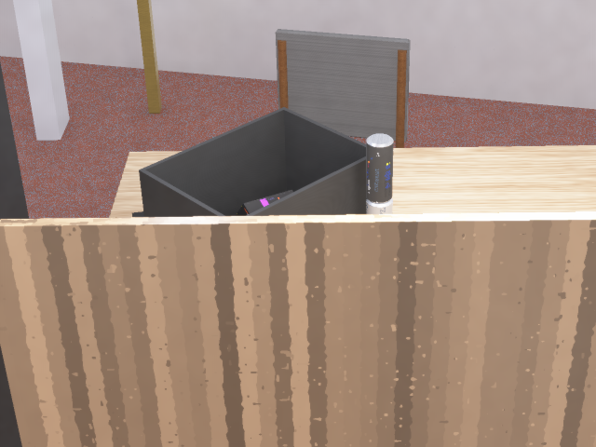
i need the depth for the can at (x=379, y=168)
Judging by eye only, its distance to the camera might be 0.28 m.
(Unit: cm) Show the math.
Real size ~ 14.1 cm
Opposite edges: (379, 133), (379, 203)
Size in the image = 203 - 133 = 70 px
Focal length ~ 1100 px
Distance = focal length * real size / size in the image = 1100 * 14.1 / 70 = 221.6 cm
